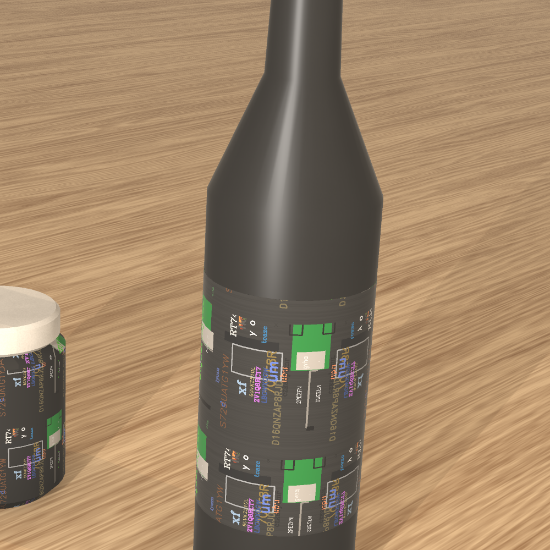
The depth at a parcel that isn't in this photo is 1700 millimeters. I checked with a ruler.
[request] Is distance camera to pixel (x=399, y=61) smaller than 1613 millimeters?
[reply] no
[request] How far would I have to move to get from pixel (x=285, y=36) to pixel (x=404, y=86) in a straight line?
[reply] roughly 1296 millimeters
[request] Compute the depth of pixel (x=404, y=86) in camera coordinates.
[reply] roughly 1828 millimeters
